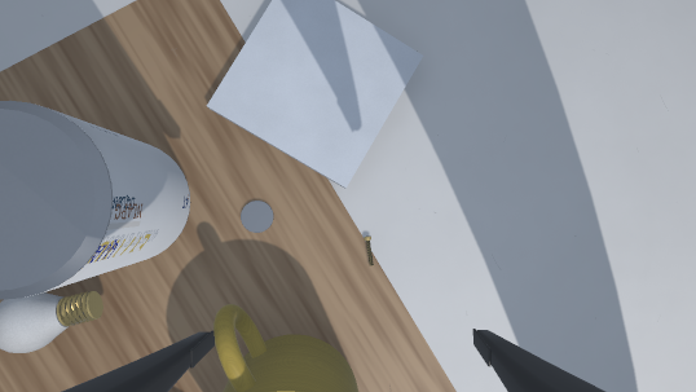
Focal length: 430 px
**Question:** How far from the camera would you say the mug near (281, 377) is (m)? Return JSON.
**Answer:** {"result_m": 0.205}

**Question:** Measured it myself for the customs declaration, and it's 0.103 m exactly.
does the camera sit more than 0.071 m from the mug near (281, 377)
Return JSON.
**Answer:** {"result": true}

